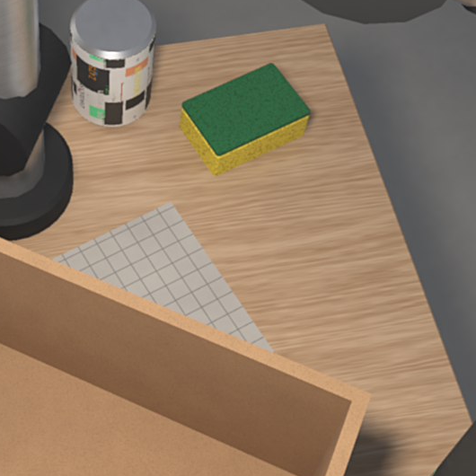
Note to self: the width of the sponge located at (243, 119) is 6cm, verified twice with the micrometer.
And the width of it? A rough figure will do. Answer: 6cm
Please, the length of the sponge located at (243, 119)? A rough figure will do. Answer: 9cm
